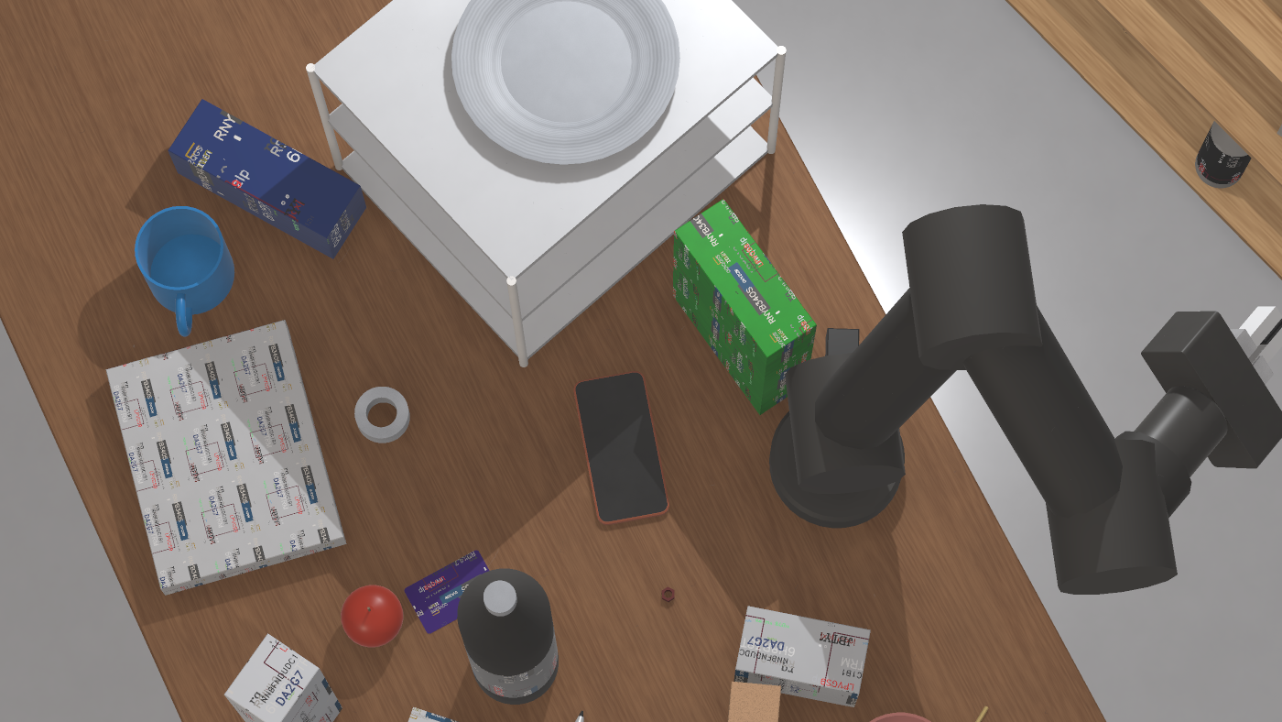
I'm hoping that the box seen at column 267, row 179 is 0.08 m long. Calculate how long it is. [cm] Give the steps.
Distance ≈ 307.8 cm
Edge pixels: (181, 131), (354, 226)
Span in pixels = √((354 - 181)² + (226 - 131)²) = 197 px
Focal length ≈ 2950 px
Real span = distance · span in pixels / focal length = 307.8 · 197 / 2950 = 20.6 cm
